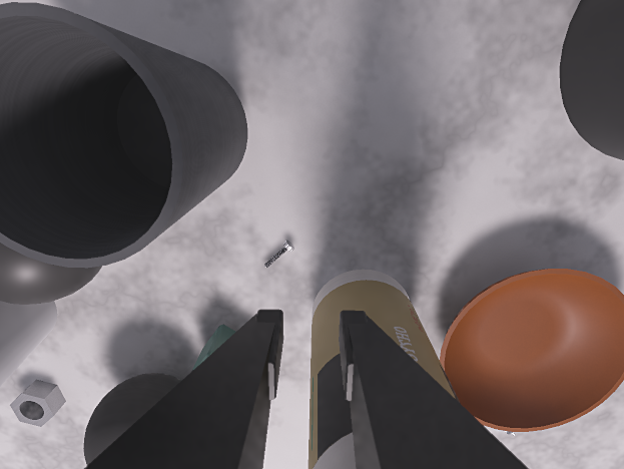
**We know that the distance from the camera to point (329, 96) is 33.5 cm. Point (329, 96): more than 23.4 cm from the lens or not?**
yes

